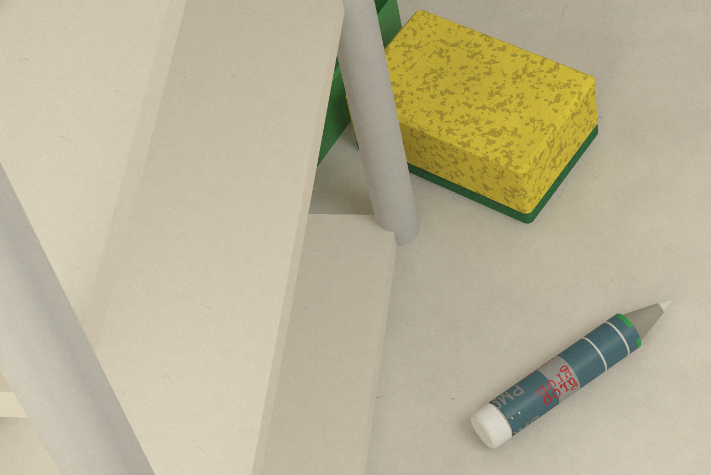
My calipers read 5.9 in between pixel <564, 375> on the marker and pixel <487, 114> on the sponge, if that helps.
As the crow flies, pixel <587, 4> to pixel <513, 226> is 6.4 in.
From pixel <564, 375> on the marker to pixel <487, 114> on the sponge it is 5.9 in.
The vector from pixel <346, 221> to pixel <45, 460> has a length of 12.1 in.
